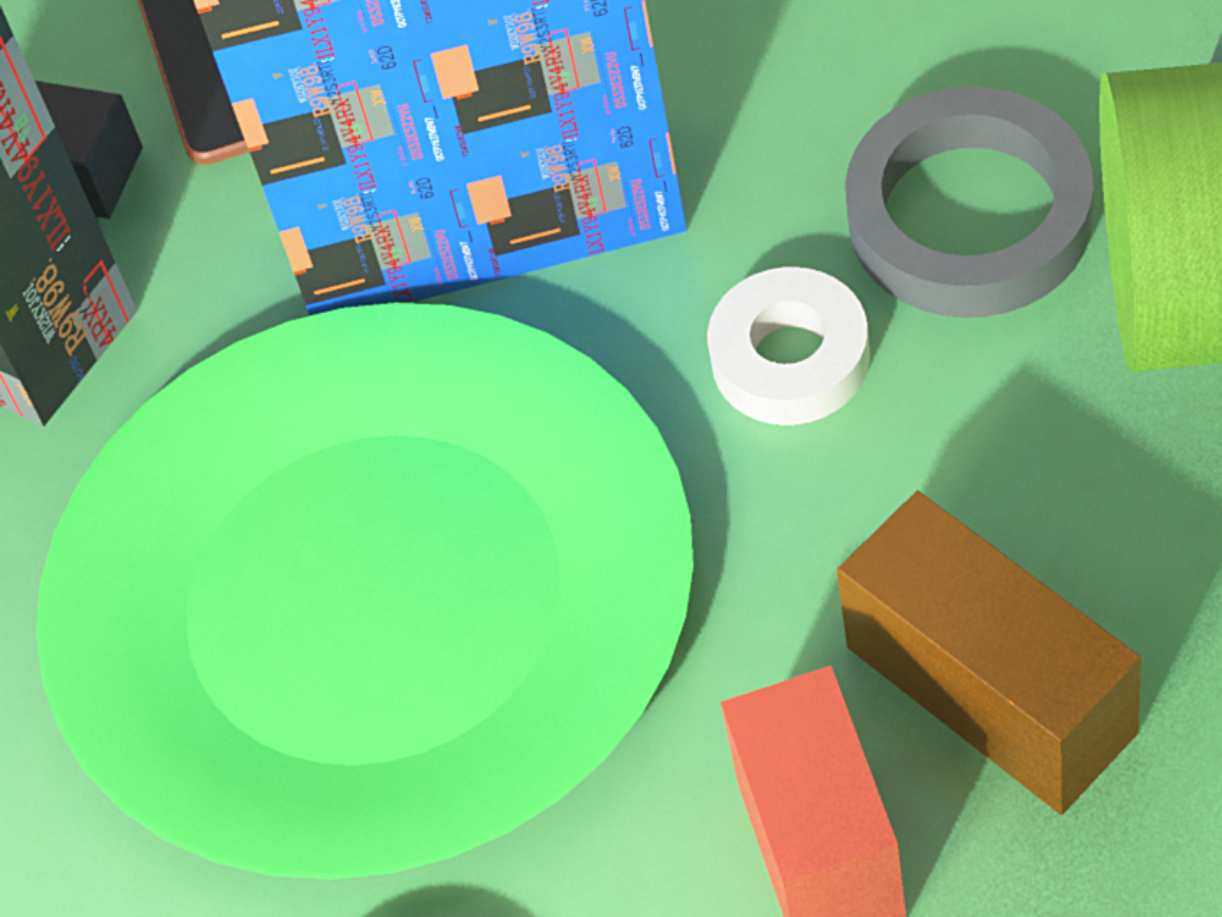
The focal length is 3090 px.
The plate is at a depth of 49.5 inches.
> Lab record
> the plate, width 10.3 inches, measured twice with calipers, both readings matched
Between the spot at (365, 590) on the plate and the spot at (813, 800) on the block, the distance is 9.4 inches.
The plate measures 10.3 inches across.
